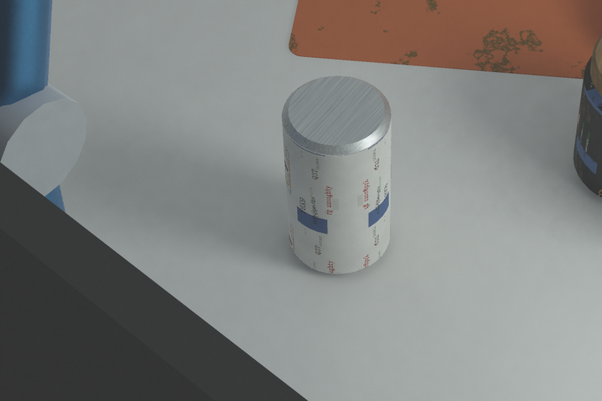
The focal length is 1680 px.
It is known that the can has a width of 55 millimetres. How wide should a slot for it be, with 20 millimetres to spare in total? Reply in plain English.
That comes to 75 millimetres.
